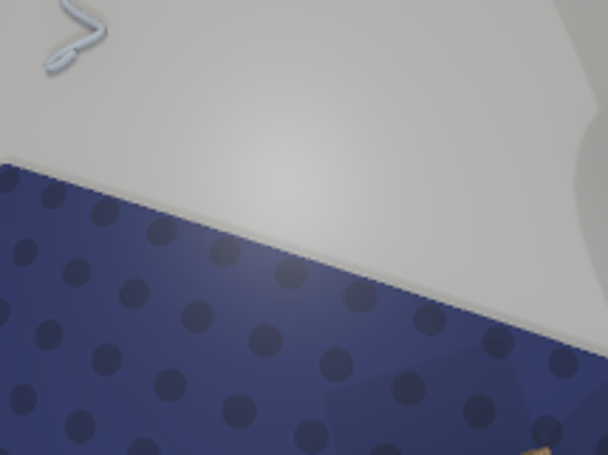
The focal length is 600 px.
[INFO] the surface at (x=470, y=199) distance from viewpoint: 28 cm
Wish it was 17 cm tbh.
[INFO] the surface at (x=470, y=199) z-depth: 28 cm
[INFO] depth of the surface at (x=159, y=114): 30 cm
